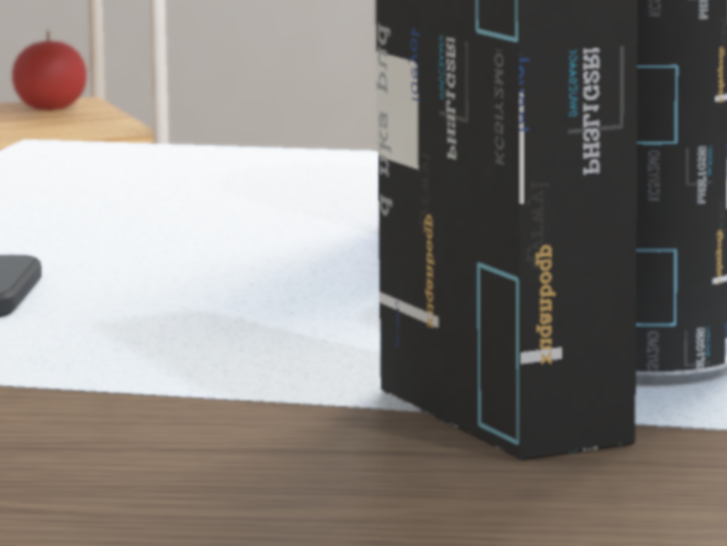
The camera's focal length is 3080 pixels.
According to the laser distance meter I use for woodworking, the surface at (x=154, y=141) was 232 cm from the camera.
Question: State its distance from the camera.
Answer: 232 cm

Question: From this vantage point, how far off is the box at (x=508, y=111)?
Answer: around 70 cm

